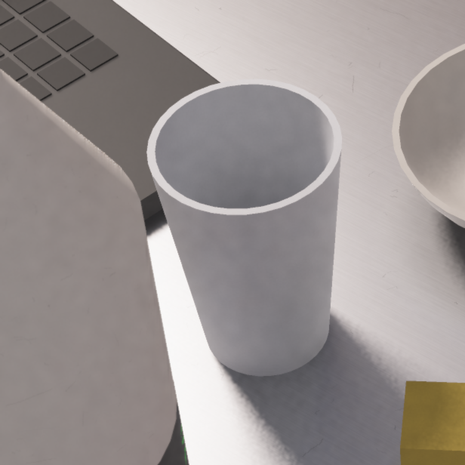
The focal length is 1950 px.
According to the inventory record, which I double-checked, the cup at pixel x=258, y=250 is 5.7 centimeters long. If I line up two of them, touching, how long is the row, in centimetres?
11.4 centimeters
